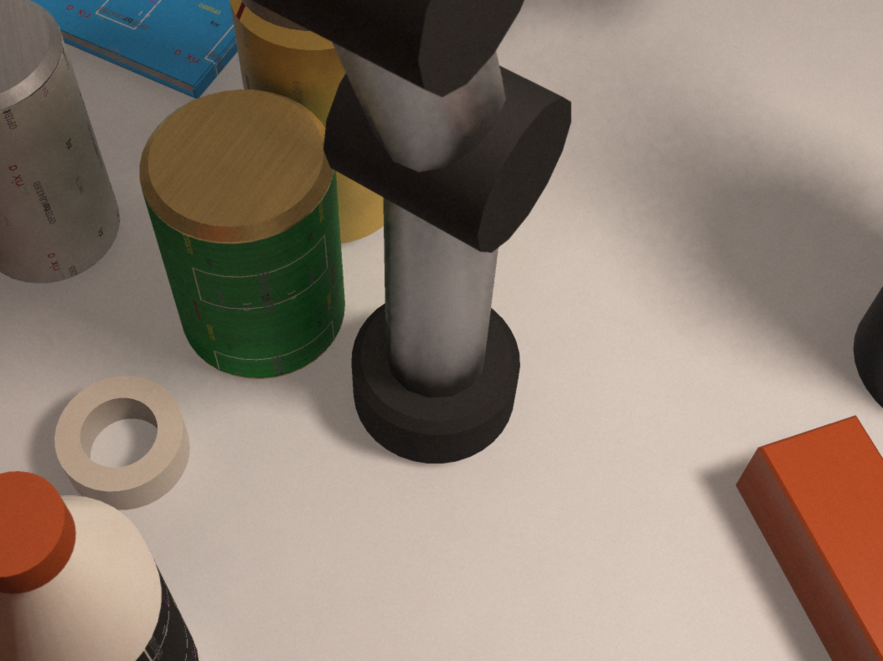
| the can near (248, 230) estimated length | 12.5 centimetres. |
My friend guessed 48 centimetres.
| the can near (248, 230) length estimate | 12.5 centimetres. |
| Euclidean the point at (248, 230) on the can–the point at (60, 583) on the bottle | 15.4 centimetres. |
